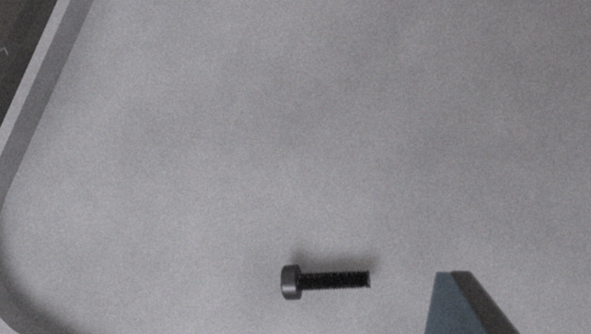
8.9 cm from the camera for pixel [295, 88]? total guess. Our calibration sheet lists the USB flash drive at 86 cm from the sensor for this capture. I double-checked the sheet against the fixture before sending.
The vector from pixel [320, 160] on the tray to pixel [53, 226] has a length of 11.2 cm.
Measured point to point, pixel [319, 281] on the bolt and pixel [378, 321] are 2.3 cm apart.
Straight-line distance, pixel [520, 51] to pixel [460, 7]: 2.4 cm.
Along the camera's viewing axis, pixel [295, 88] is 17.6 cm out.
